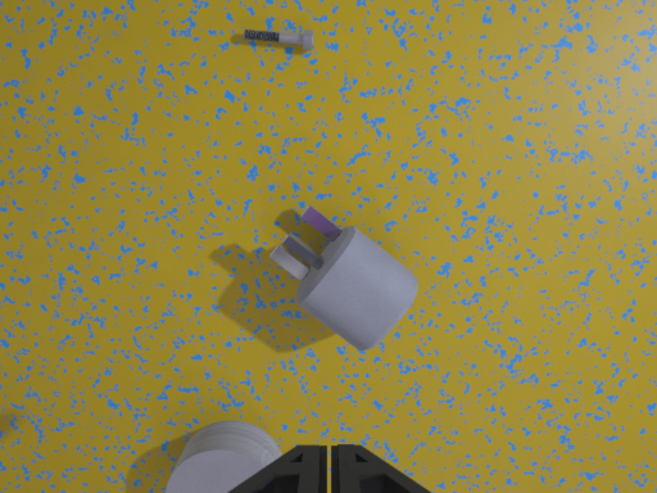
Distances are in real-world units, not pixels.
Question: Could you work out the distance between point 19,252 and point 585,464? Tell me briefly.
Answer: Estimated: 291 mm.

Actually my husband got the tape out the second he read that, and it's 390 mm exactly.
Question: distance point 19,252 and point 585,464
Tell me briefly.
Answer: I'll go with the given 390 mm.

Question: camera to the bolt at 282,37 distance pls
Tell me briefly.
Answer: Depth: 236 mm.

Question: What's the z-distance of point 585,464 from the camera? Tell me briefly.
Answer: That's 295 mm.

